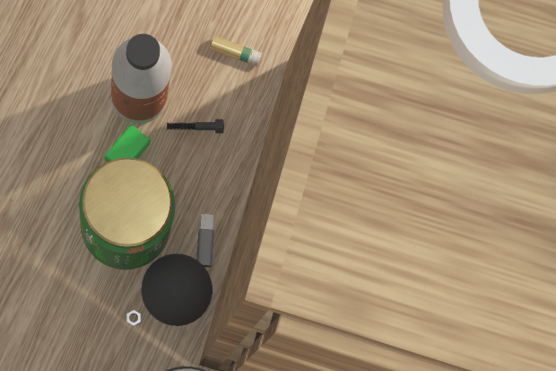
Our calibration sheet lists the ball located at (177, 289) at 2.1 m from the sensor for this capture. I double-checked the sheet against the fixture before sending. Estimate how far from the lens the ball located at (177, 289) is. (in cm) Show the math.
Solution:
Depth = 210.0 cm (given)
No estimate is needed, so the answer is 210.0 cm.
